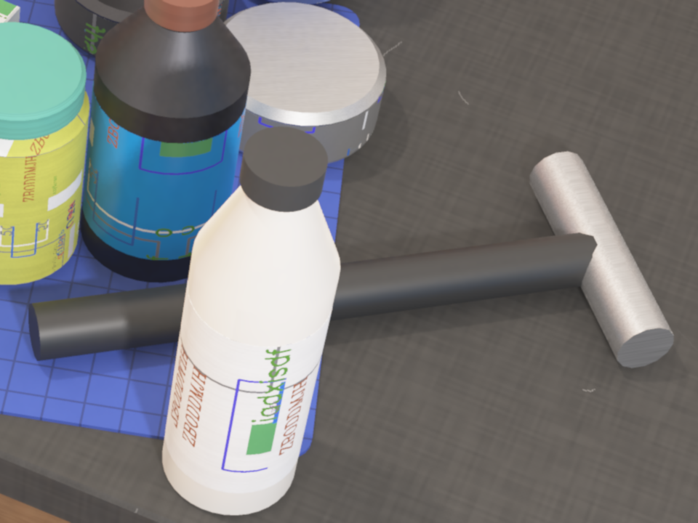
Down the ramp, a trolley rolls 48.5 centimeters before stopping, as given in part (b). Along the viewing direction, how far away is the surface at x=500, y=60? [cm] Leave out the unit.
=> 107.6
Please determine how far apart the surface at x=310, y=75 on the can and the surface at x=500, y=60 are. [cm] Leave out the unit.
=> 12.8
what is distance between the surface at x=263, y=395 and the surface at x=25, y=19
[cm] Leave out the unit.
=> 31.7
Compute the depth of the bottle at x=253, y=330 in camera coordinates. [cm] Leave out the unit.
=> 77.5
